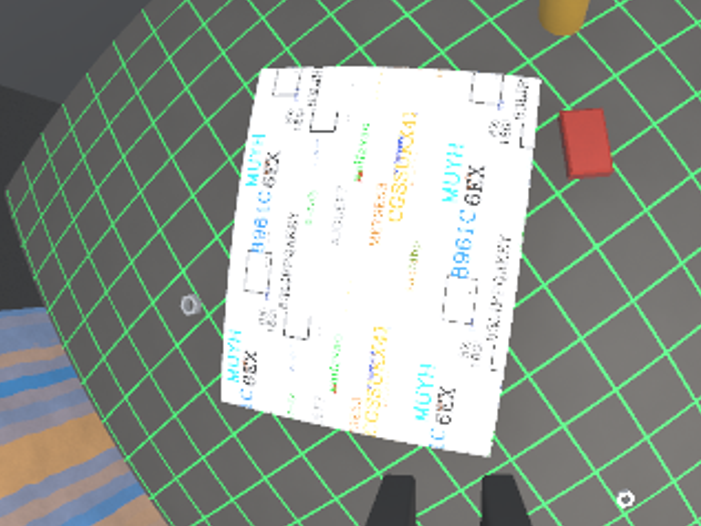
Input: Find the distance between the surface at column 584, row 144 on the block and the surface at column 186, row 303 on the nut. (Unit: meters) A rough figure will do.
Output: 0.27m
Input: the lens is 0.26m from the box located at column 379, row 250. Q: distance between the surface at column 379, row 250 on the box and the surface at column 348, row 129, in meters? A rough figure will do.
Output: 0.07m
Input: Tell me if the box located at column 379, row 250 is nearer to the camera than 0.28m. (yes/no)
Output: yes
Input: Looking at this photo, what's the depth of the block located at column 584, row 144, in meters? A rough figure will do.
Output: 0.23m
